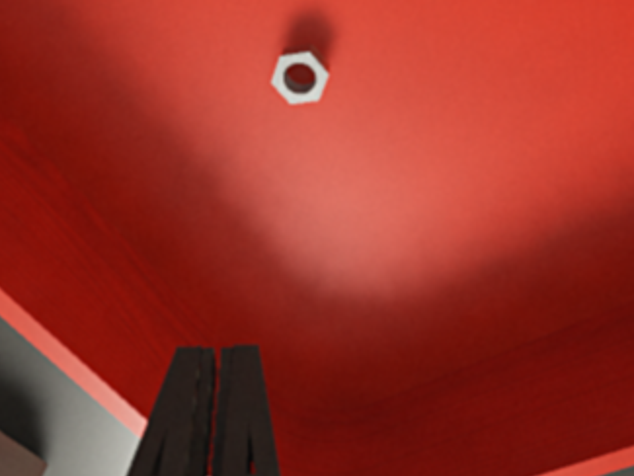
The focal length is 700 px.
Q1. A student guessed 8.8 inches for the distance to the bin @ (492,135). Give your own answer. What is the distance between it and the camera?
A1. roughly 7.4 inches

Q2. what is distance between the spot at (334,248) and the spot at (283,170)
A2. roughly 1.2 inches

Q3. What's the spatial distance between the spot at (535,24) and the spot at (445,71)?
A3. roughly 0.9 inches

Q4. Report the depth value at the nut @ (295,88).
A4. roughly 7.1 inches

